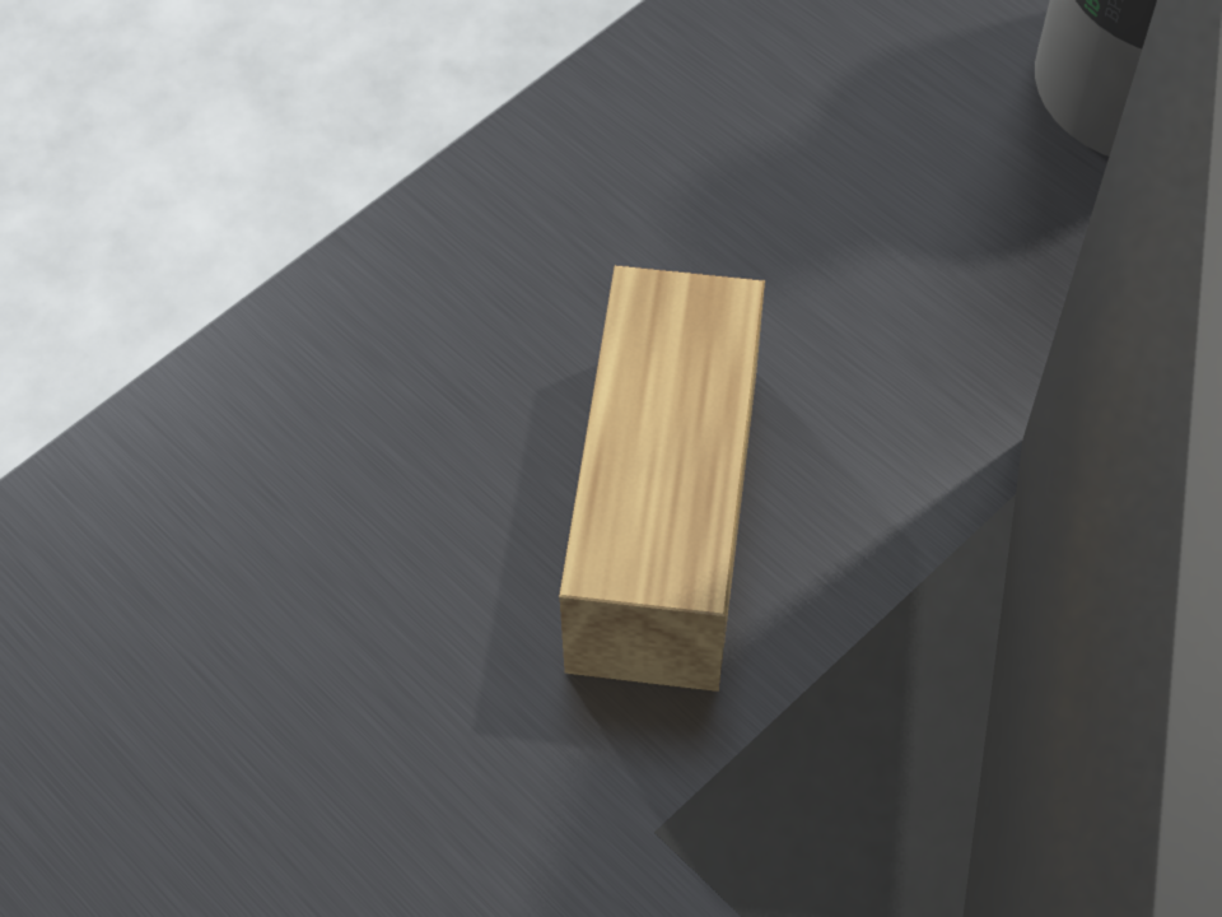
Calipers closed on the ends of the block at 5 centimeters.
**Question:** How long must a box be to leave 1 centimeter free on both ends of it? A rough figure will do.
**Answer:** 7 centimeters

